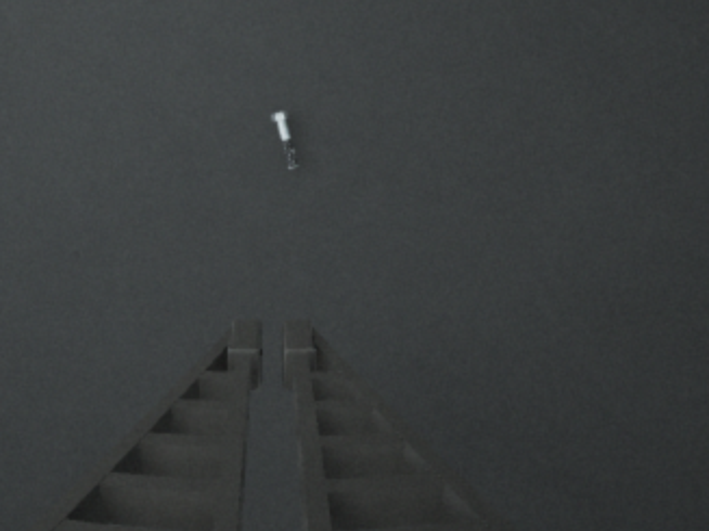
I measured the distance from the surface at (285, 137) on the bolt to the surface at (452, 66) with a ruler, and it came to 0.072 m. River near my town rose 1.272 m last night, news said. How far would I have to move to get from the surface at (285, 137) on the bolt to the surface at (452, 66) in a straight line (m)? 0.072
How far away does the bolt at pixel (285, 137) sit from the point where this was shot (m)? 0.197
